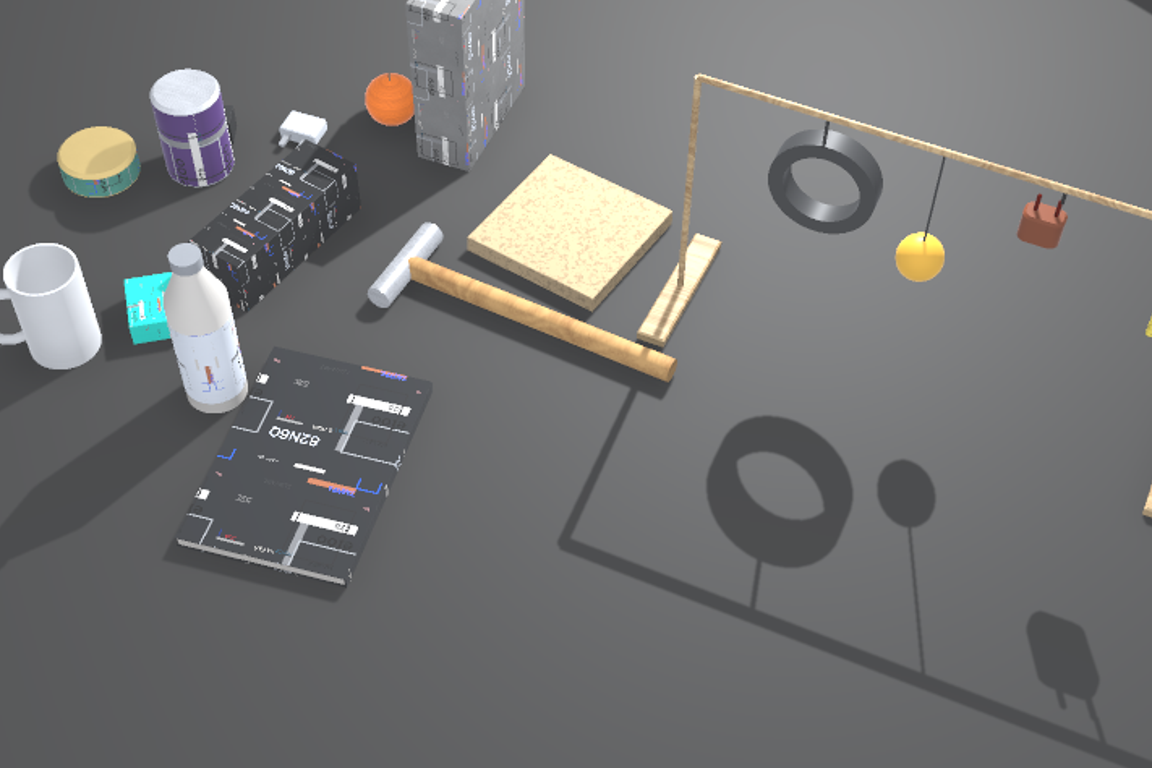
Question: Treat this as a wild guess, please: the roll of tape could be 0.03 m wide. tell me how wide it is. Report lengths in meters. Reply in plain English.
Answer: roughly 0.1 m

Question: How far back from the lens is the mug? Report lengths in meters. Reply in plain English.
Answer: 1.66 m or so.

